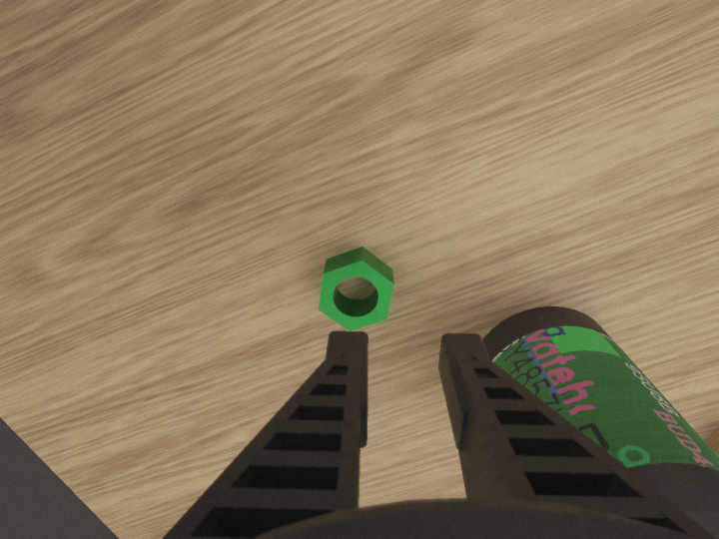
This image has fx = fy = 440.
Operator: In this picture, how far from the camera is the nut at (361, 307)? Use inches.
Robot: 6.7
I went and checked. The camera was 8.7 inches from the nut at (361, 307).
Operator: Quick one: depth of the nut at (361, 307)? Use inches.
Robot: 8.7
